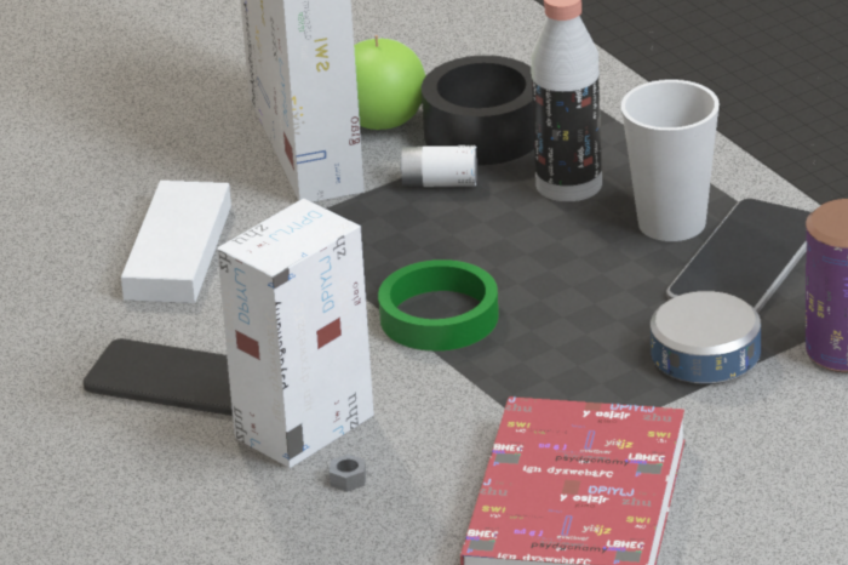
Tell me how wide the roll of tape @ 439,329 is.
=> ~0.09 meters
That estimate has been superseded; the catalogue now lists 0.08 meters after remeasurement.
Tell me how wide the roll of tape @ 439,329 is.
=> 0.08 meters
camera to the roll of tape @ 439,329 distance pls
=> ~2.55 meters
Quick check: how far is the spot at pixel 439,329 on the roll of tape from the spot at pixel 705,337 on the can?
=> ~0.18 meters
